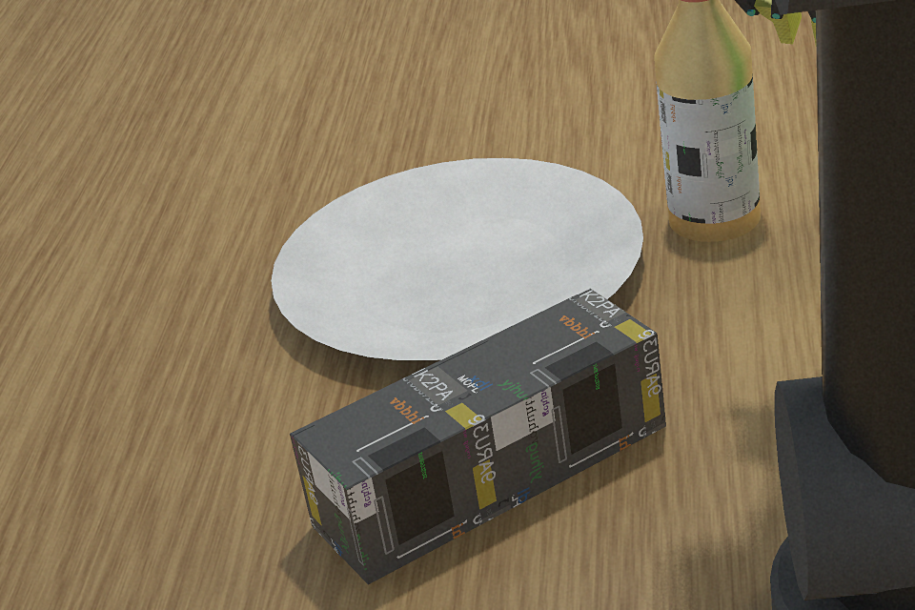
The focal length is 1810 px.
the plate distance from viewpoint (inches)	50.5
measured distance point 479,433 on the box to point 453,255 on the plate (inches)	11.6
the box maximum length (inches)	8.8
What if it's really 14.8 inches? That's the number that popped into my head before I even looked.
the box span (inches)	8.8
